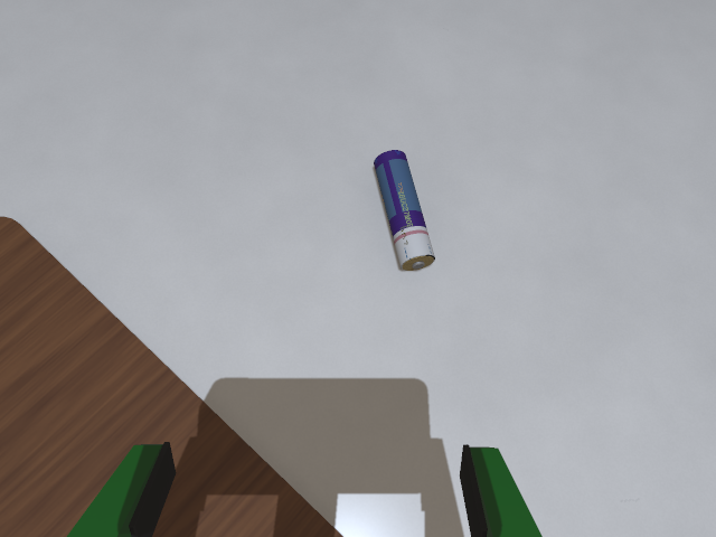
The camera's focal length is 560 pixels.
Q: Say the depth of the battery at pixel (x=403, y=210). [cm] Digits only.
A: 22
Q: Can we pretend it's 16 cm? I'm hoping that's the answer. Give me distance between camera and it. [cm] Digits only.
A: 22
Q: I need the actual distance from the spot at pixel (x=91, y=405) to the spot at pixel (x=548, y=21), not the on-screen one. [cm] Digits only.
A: 28
